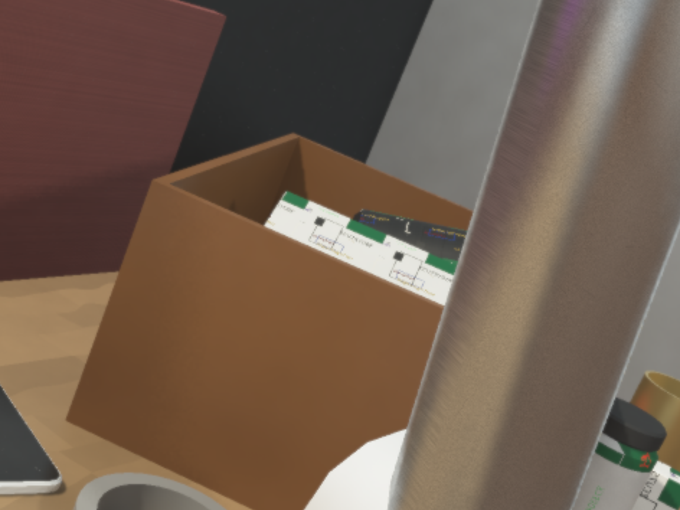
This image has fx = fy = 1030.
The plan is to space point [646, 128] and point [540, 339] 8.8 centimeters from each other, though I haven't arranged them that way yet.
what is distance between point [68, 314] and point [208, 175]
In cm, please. Approx. 19.5 centimeters.
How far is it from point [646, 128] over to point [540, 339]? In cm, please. Approx. 7.7 centimeters.
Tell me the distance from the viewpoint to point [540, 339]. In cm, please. Approx. 34.6 centimeters.
